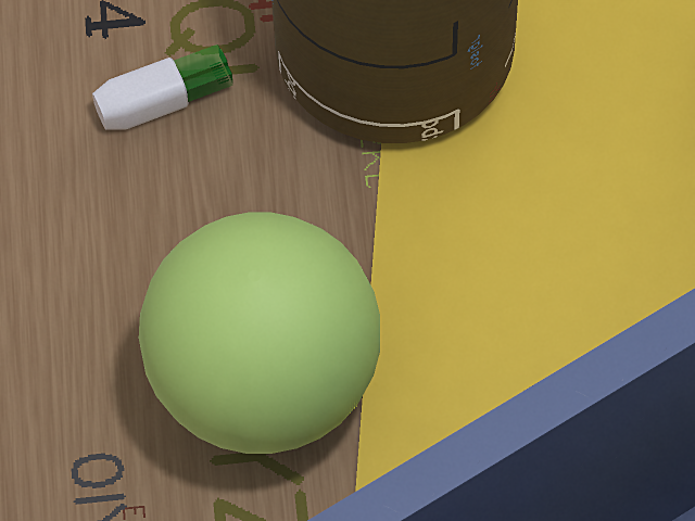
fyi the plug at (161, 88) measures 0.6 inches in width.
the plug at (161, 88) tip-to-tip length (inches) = 1.6
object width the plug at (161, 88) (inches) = 0.6
